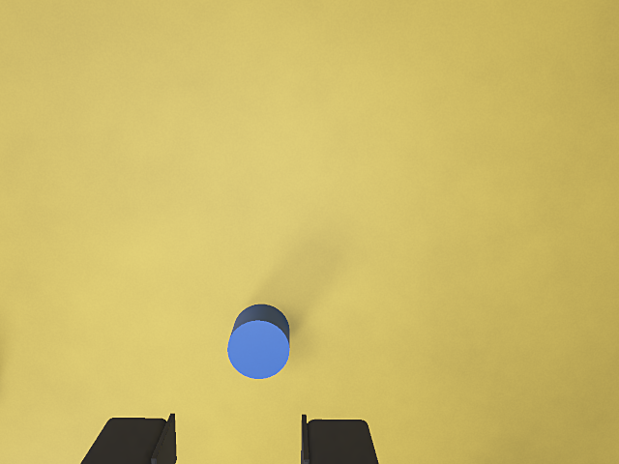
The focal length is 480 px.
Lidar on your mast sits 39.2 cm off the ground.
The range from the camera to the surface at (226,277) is 20.6 cm.
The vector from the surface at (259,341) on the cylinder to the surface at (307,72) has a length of 10.9 cm.
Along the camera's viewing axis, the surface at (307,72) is 19.2 cm out.
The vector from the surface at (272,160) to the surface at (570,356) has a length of 15.7 cm.
